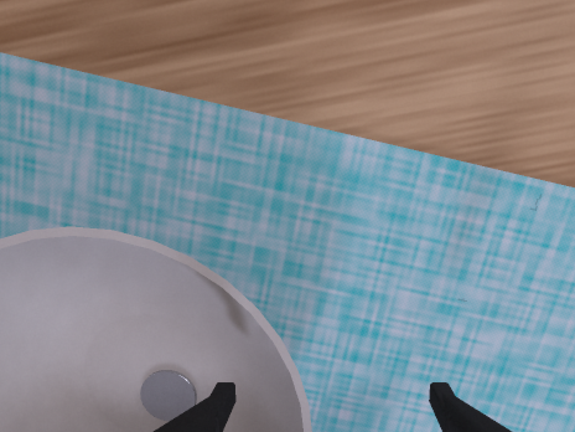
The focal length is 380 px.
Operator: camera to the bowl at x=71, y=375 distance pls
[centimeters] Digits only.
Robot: 17.9
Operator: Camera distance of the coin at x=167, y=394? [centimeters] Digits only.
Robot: 17.2
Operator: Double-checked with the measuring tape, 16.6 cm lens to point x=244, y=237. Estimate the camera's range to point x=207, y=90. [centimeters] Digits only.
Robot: 16.4
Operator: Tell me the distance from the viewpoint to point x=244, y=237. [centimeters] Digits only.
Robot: 16.6
